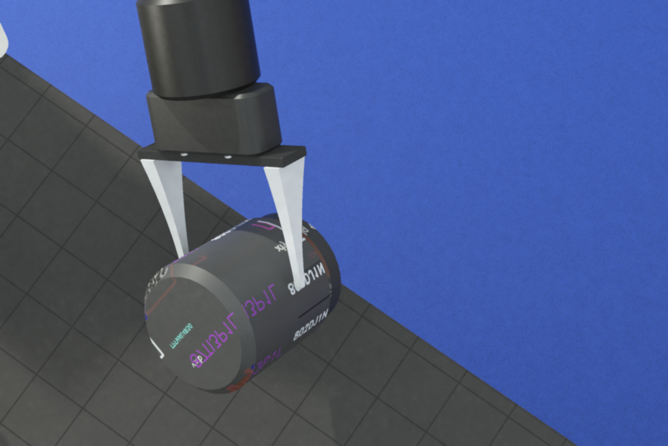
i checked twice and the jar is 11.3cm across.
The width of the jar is 11.3cm.
